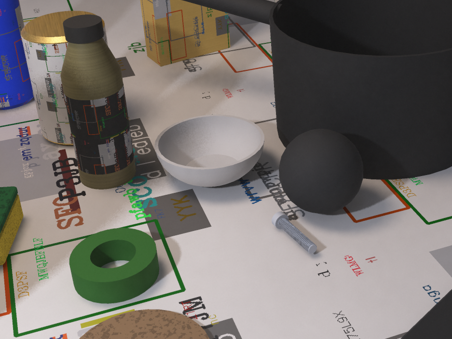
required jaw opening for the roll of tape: 59 mm
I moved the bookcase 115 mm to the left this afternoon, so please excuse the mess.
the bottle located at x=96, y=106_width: 47 mm
